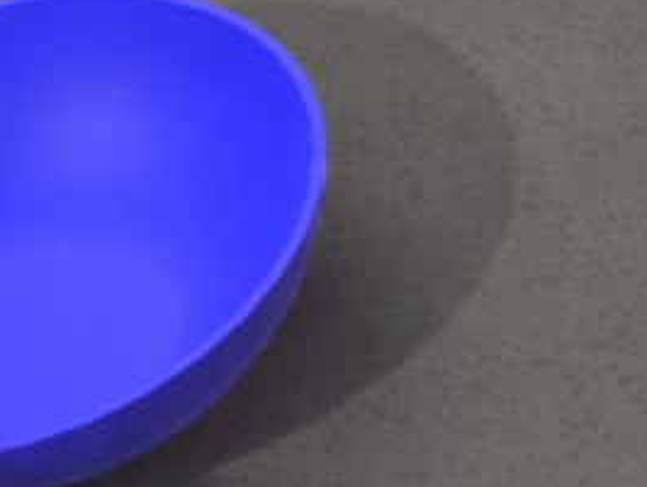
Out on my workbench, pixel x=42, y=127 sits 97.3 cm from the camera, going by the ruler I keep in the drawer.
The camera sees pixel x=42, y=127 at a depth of 97.3 cm.
